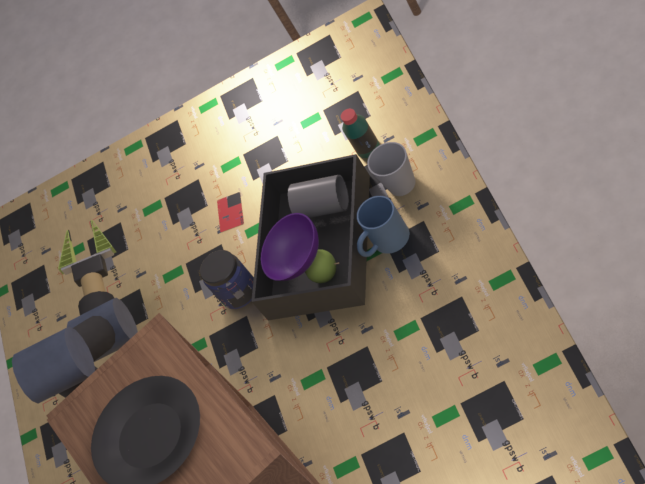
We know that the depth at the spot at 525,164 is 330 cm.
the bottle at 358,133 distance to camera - 233 cm.
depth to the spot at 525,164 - 330 cm.
